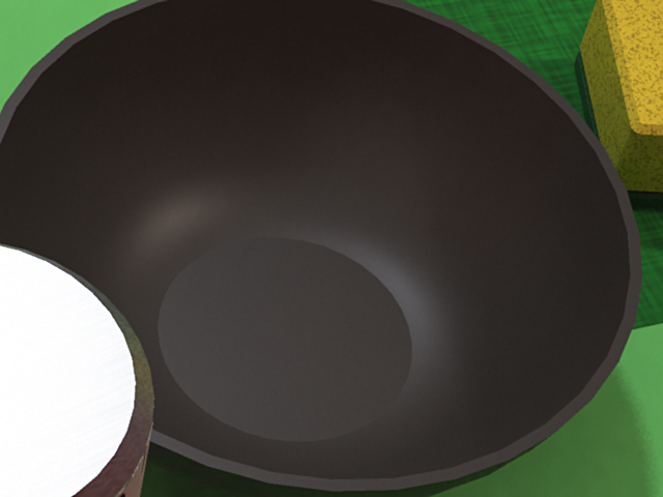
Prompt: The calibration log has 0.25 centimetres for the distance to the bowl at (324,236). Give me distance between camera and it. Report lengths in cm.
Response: Roughly 58.6 centimetres. The 0.25 centimetres figure must have the wrong number or unit.

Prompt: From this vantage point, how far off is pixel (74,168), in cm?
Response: 55.7 centimetres.

